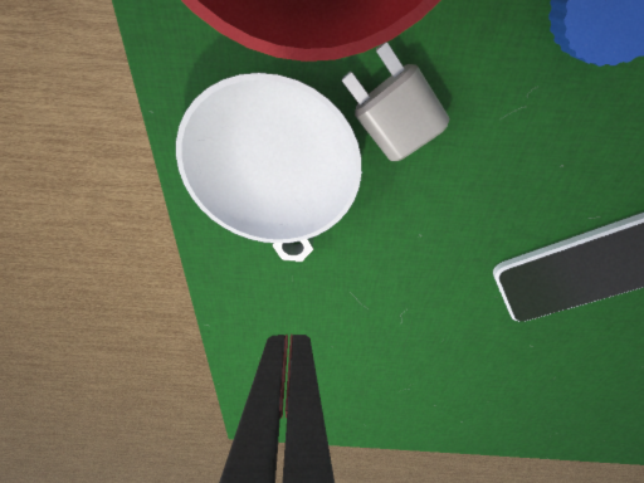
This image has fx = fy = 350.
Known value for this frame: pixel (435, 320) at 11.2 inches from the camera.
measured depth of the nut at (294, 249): 9.3 inches
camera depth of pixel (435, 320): 11.2 inches
